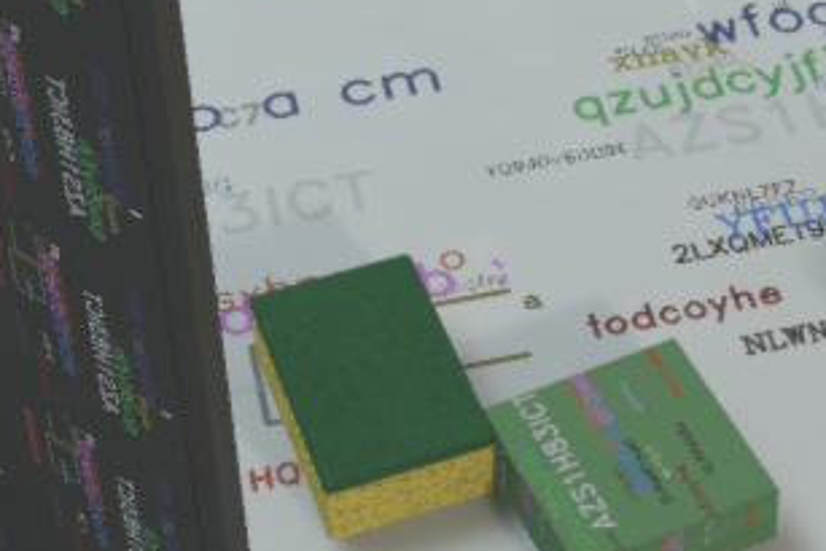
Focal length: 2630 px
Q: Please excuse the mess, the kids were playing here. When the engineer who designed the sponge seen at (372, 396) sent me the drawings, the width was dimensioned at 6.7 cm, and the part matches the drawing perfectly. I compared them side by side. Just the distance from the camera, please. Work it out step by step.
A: Actual span ~ 6.7 cm (given)
Opposite edges: (287, 427), (457, 360)
Span in pixels = sqrt((457 - 287)**2 + (427 - 360)**2) = 183 px
Distance from the camera = focal length * actual span / span in pixels = 2630 * 6.7 / 183 = 96.3 cm
